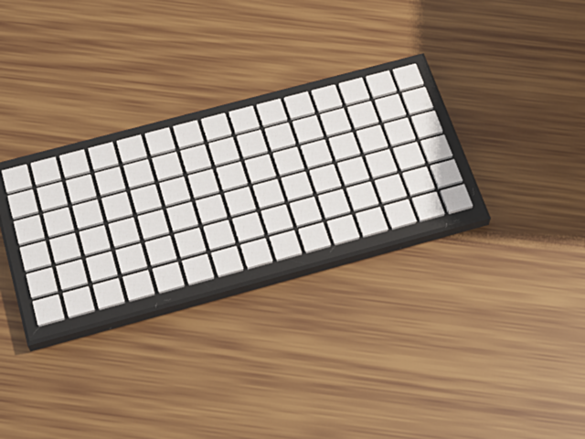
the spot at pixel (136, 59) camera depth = 36.6 inches
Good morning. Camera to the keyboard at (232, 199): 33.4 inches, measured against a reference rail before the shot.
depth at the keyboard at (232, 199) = 33.4 inches
